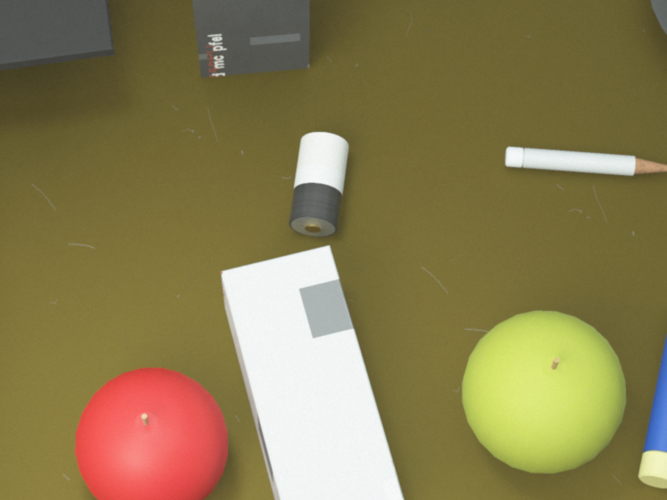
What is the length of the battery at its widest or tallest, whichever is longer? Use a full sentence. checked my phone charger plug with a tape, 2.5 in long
Along its longest axis, the battery measures 2.2 in.
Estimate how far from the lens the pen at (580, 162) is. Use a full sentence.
The camera sees the pen at (580, 162) at a depth of 35.6 in.
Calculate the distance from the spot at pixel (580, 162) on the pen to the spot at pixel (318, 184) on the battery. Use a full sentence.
The segment joining the spot at pixel (580, 162) on the pen and the spot at pixel (318, 184) on the battery has a length of 5.6 in.
